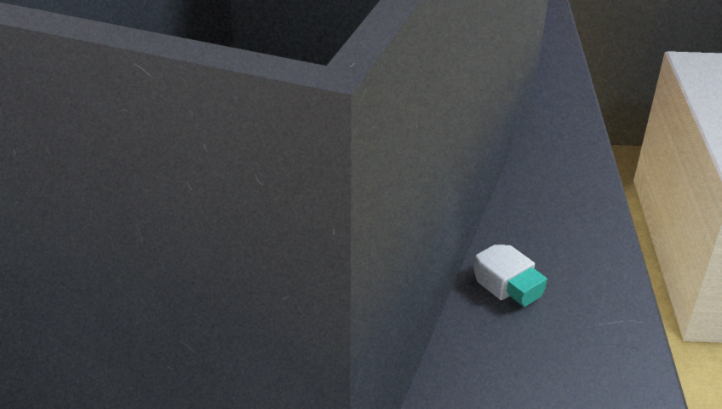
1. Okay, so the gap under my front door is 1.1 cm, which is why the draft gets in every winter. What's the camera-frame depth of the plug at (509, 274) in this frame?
38.8 cm.
